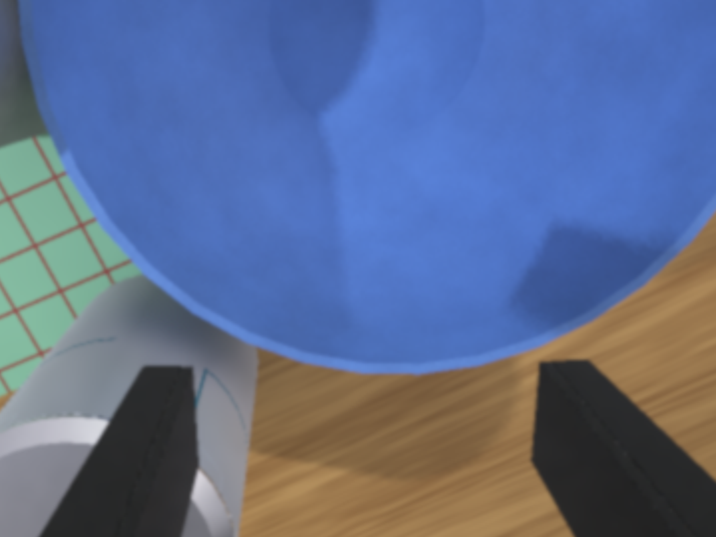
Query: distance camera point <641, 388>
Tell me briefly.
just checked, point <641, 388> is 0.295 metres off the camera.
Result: Depth: 0.295 metres.
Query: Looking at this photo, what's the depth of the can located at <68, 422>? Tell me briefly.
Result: It's 0.152 metres away.
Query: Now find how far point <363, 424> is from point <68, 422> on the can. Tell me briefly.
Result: It comes to 0.157 metres.
